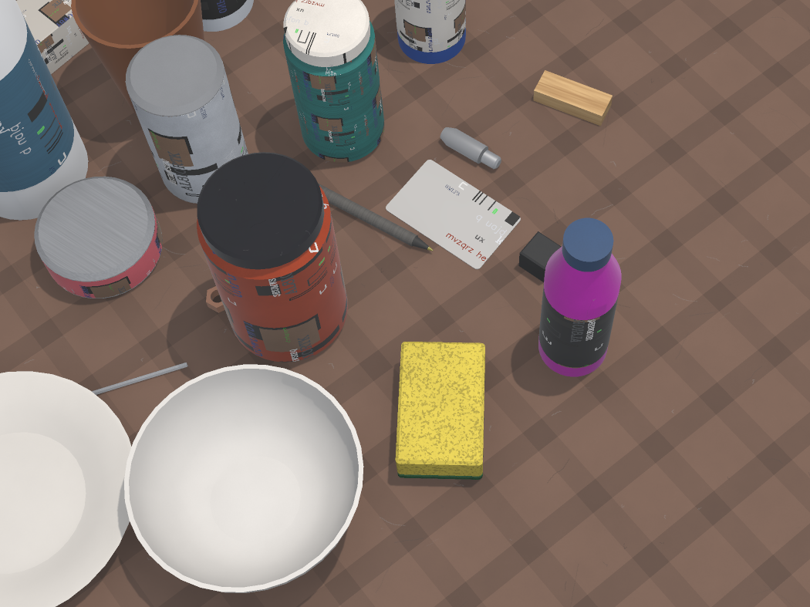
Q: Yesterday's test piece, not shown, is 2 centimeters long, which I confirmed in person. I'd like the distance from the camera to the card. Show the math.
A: Actual size ≈ 8.5 cm
Endpoints: (407, 183), (499, 244)
Size in pixels = √((499 - 407)² + (244 - 183)²) = 110 px
Focal length ≈ 1370 px
Distance = focal length × actual size / size in pixels = 1370 × 8.5 / 110 = 105.9 cm
